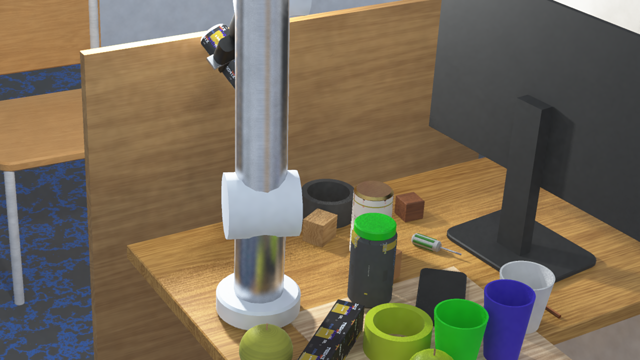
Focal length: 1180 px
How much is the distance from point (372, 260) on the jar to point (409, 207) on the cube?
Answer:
0.31 m
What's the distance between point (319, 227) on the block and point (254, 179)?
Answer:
0.32 m
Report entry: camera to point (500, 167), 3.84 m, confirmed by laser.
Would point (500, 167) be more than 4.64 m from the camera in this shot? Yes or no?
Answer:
No
